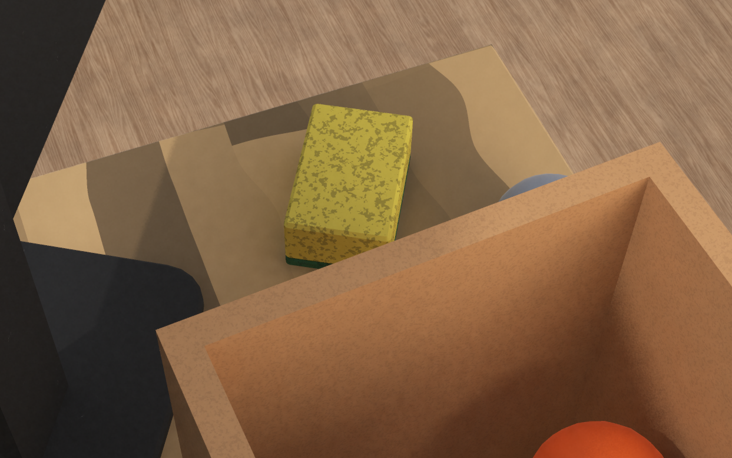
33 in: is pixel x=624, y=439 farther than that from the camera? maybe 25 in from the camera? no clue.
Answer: No.
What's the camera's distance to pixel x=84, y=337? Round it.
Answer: 27 in.
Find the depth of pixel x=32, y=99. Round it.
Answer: 25 in.
